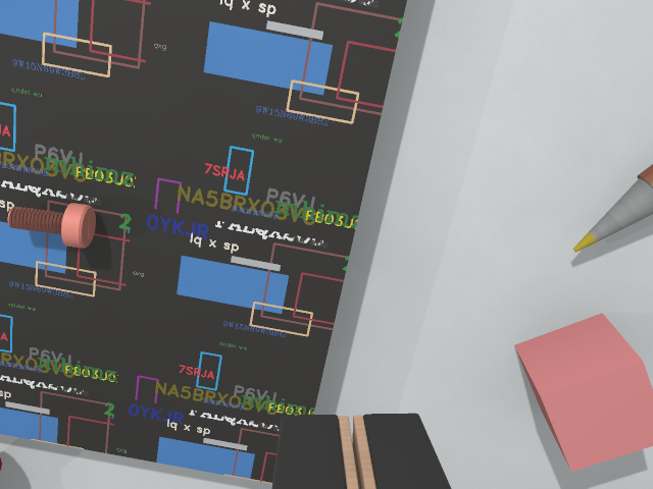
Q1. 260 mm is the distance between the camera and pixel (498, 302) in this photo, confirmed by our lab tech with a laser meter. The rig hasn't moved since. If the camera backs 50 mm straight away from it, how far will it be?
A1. It works out to 310 mm.

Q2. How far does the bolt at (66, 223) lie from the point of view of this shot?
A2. 212 mm from the camera.

